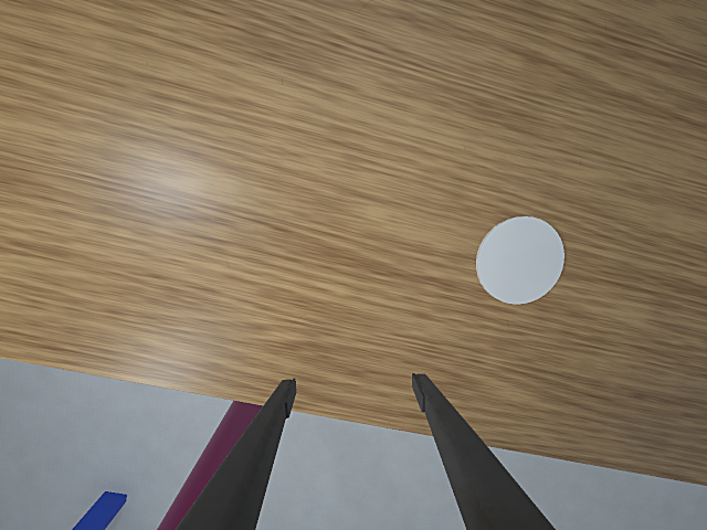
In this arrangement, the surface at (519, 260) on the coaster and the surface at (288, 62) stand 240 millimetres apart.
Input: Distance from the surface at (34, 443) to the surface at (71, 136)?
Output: 1437 millimetres.
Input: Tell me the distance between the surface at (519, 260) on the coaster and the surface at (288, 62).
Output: 240 millimetres.
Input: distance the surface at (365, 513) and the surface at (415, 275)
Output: 1326 millimetres.
